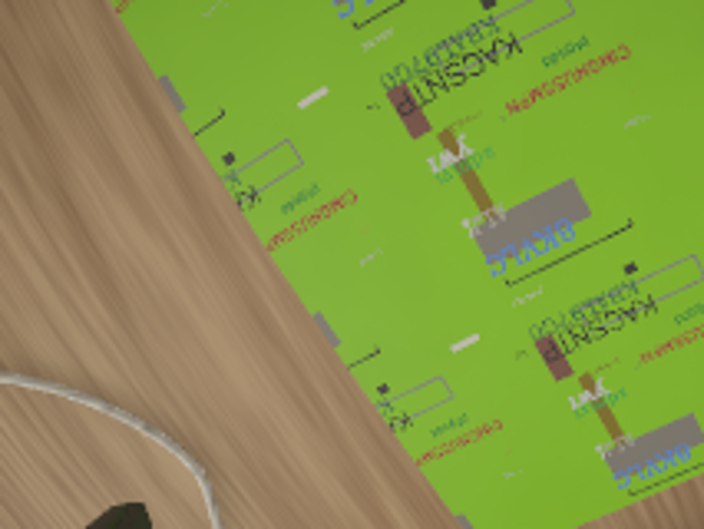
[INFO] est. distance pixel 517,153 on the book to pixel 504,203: 13 mm
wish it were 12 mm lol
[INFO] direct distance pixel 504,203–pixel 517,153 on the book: 13 mm
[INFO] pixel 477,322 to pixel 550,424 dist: 37 mm
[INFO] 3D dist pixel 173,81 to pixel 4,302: 102 mm
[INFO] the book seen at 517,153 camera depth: 191 mm
